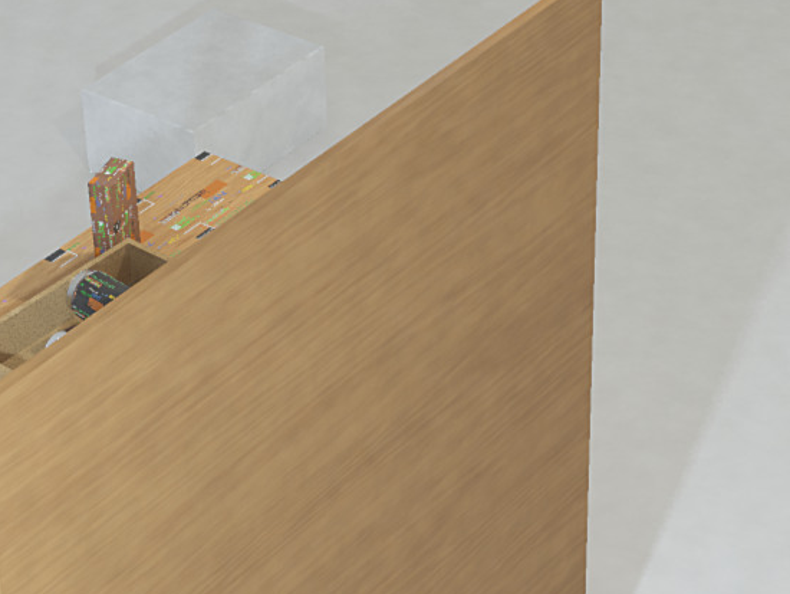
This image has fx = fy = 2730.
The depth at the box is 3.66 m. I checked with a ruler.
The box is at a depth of 3.66 m.
